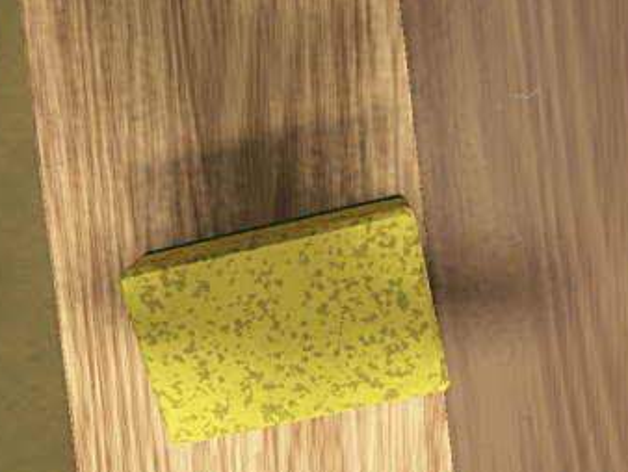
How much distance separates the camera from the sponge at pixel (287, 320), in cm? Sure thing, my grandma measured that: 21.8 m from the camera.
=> Roughly 21.8 cm. The 21.8 m figure must have the wrong number or unit.
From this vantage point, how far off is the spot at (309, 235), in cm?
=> Approximately 21.2 cm.
